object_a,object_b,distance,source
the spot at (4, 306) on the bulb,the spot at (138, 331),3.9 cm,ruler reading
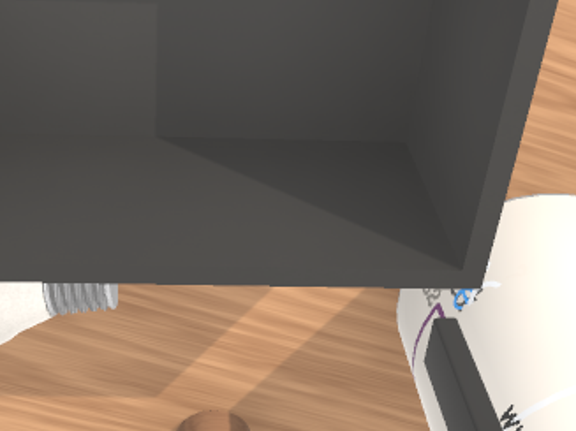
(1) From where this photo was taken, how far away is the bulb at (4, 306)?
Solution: 16.1 cm
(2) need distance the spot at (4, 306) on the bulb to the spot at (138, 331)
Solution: 3.9 cm
